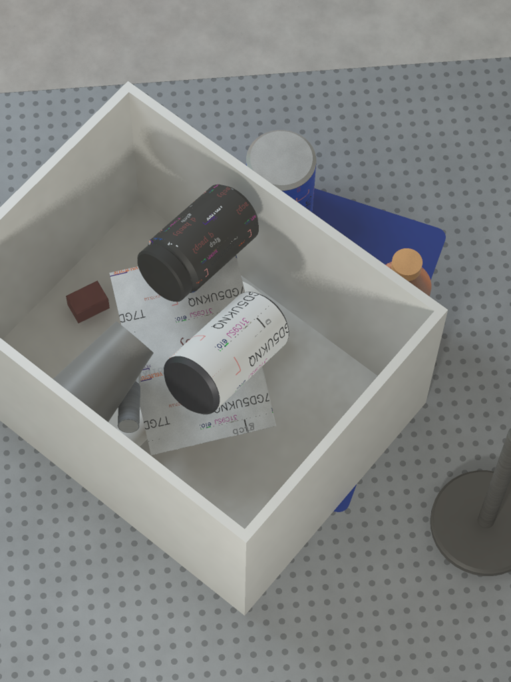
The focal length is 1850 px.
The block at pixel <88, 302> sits 1.96 m from the camera.
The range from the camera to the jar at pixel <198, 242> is 1.77 m.
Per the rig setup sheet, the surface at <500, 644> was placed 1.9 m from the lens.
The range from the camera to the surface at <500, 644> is 1.9 m.
